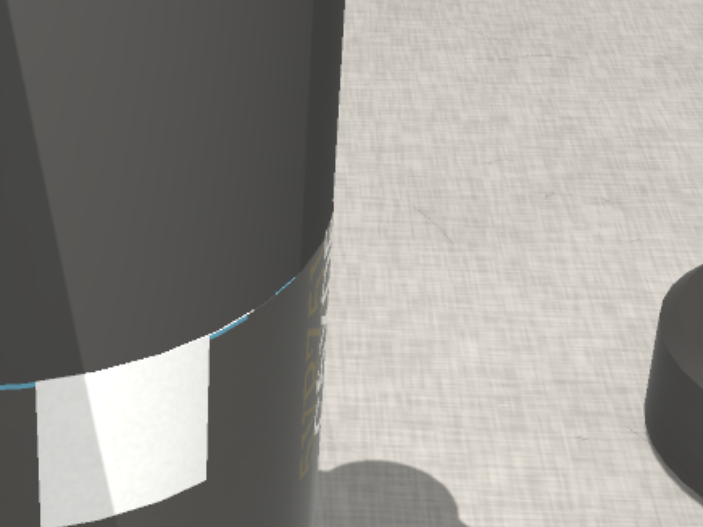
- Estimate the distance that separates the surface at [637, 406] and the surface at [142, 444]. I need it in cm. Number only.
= 27.7
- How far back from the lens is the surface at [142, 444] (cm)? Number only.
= 19.4
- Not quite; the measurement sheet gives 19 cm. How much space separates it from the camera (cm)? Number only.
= 19
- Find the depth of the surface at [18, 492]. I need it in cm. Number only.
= 18.6
